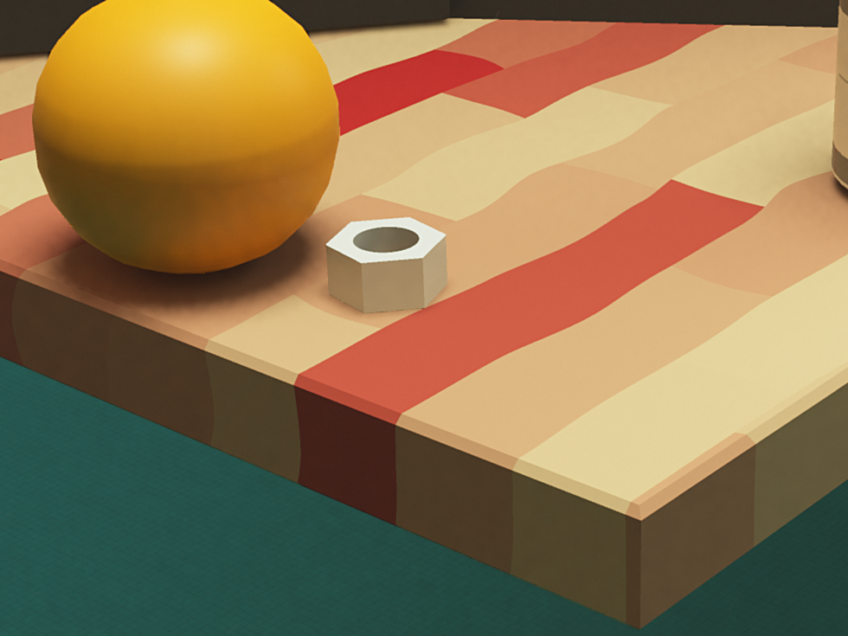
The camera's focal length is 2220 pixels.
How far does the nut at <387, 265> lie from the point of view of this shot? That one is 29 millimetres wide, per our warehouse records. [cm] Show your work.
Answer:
Physical span = 2.9 cm (from the question)
Edges: (327, 270), (446, 260)
Span in the image = sqrt((446 - 327)**2 + (270 - 260)**2) = 119 px
Distance from the camera = focal length * physical span / span in the image = 2220 * 2.9 / 119 = 54.1 cm
